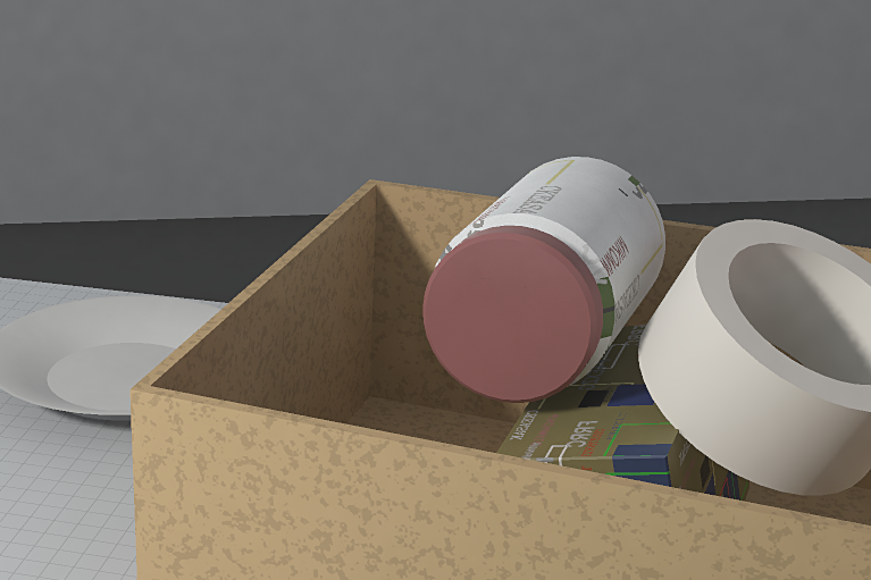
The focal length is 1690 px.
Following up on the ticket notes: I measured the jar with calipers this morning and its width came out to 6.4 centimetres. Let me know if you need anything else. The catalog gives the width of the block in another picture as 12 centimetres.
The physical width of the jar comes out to 6.4 centimetres.
